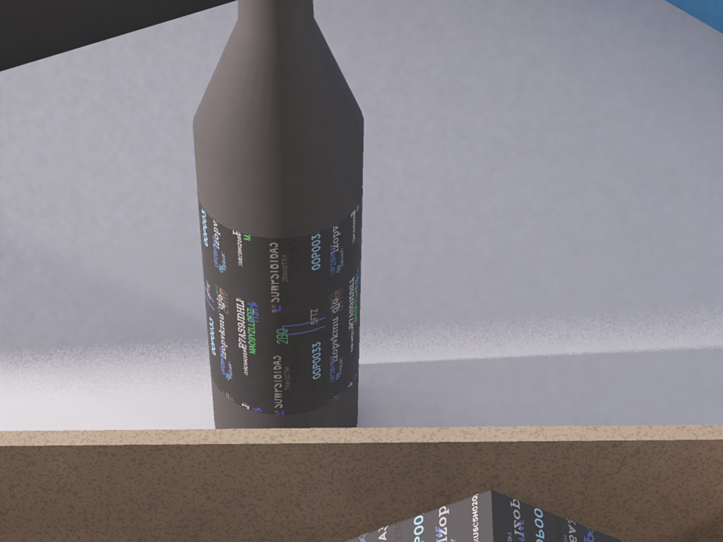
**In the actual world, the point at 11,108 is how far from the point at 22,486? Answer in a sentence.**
In the real scene, the point at 11,108 and the point at 22,486 are separated by 51.5 cm, point to point.

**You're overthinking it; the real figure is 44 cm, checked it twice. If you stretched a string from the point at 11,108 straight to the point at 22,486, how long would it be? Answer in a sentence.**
The Euclidean distance from the point at 11,108 to the point at 22,486 measures 44 cm.

